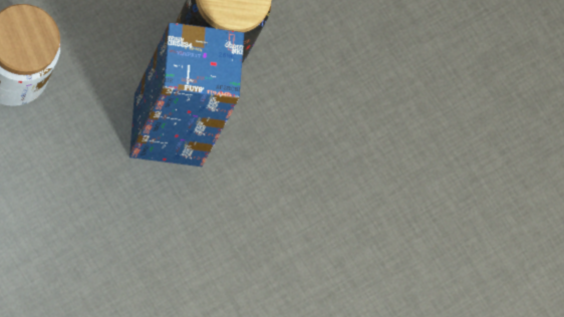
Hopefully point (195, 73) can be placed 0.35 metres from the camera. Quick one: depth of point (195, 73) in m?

It's about 4.56 metres away.

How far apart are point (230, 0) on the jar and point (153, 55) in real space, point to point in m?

It comes to 0.09 metres.

